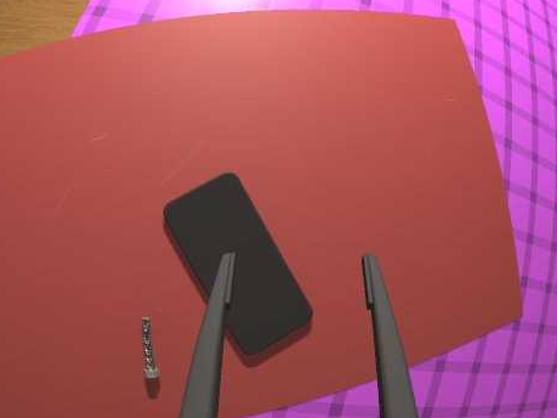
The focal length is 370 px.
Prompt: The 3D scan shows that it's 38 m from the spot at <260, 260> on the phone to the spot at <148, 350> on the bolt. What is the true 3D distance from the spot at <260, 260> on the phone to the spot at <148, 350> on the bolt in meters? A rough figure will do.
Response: About 0.13 m, going by the photo. Is 38 m a typo?

